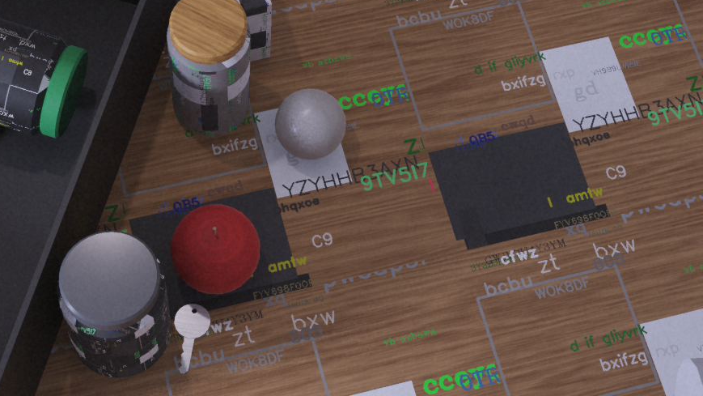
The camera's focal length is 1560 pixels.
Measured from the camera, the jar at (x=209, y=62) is 1155 mm away.
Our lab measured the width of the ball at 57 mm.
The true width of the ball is 57 mm.
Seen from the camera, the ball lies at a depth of 1252 mm.
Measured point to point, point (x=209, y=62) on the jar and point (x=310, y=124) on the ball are 109 mm apart.
